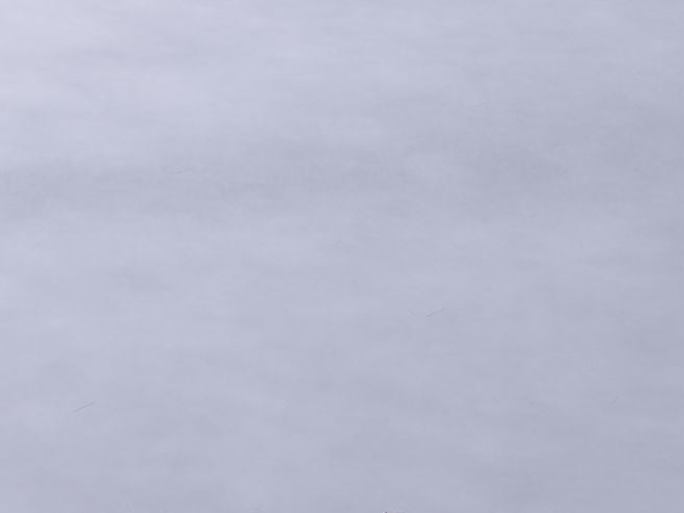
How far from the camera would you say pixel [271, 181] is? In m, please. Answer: 1.75 metres
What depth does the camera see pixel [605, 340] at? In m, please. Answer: 1.6 metres
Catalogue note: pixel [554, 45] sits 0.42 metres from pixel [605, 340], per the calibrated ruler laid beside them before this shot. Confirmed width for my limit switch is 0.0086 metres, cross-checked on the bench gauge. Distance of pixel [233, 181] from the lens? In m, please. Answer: 1.76 metres
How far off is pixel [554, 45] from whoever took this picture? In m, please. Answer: 2 metres
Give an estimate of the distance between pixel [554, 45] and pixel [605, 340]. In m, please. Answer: 0.42 metres
